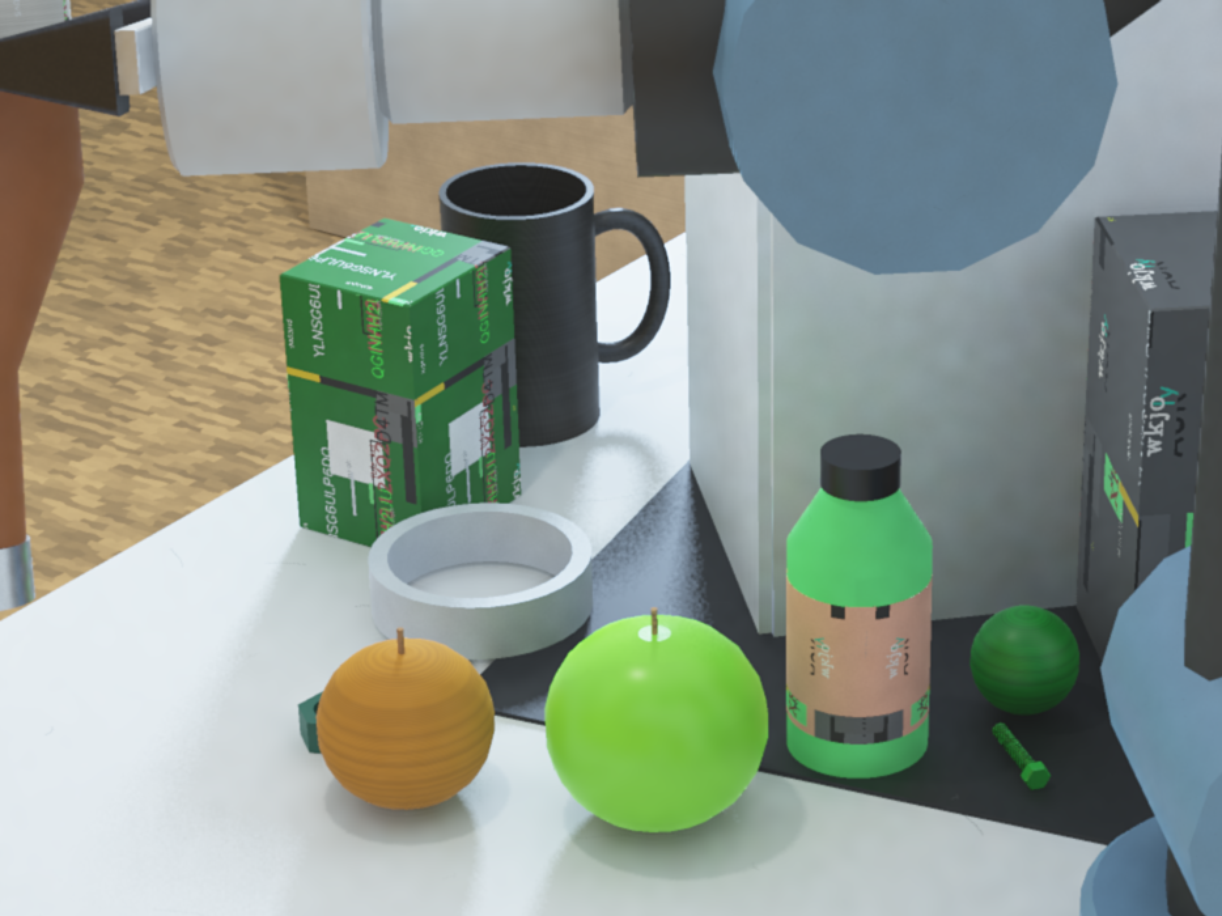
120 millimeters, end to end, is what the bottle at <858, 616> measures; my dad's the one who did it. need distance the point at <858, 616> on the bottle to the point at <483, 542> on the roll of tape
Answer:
approx. 219 millimeters
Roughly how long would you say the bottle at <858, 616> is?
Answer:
120 millimeters
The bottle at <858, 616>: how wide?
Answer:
approx. 49 millimeters
